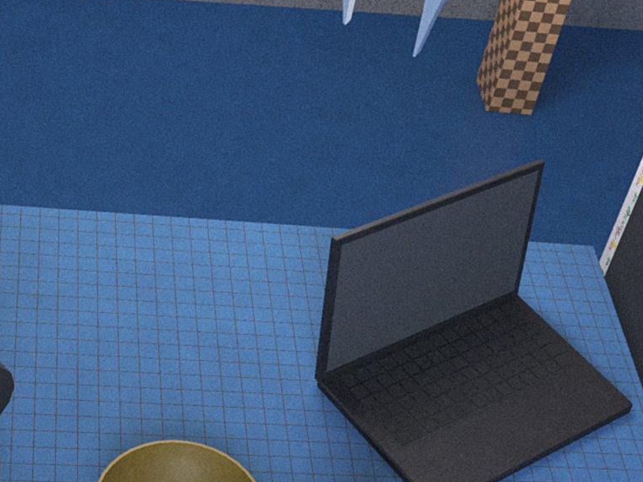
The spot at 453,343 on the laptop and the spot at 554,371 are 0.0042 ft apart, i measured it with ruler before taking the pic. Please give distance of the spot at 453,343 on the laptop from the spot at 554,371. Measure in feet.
Roughly 0.4 ft. The 0.0042 ft figure must have the wrong number or unit.

